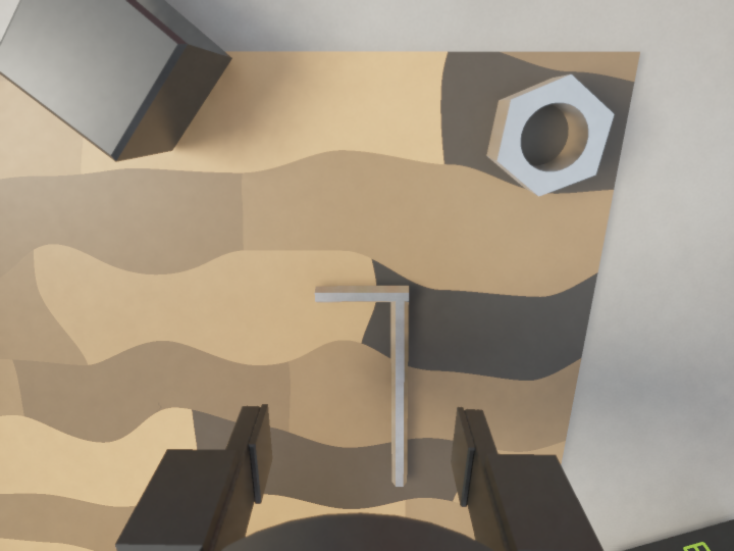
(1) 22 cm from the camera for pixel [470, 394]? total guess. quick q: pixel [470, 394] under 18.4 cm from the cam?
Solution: Yes
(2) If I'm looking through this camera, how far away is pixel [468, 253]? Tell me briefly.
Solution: It's roughly 14 cm from the lens.
